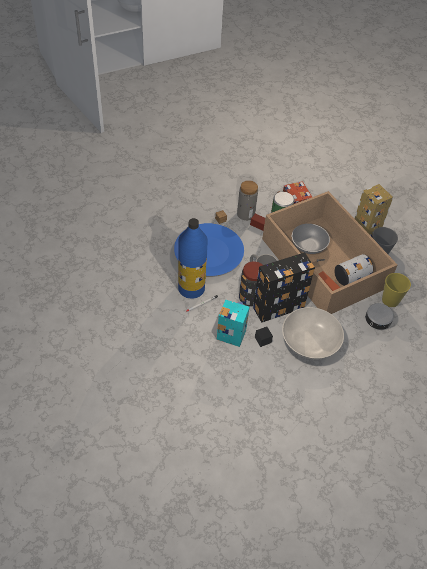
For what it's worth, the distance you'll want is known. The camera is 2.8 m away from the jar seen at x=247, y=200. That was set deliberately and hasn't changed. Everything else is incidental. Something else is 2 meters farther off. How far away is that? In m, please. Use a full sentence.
It works out to 4.8 meters.
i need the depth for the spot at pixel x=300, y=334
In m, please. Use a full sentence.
The z-distance from the camera to the spot at pixel x=300, y=334 is 2.53 meters.
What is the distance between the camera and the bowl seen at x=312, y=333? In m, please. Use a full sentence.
The distance between the lens and the bowl seen at x=312, y=333 is 2.54 meters.
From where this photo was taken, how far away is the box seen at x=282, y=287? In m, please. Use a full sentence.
The box seen at x=282, y=287 is at a depth of 2.43 meters.
